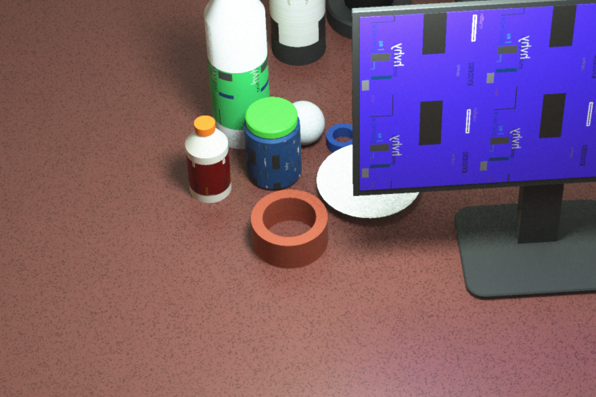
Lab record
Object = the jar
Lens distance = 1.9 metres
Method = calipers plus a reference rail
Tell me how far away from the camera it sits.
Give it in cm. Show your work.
Distance = 190.0 cm (from the question)
There's nothing to calculate: the depth is 190.0 cm.
